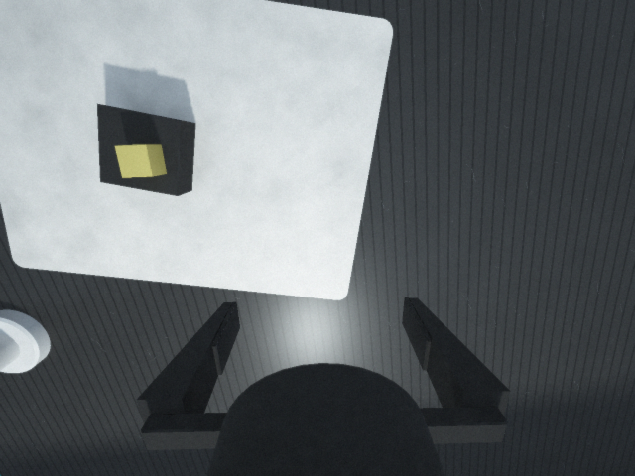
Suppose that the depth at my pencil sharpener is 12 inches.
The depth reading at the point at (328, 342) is 16.2 inches.
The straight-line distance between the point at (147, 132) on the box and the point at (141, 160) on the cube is 1.5 inches.
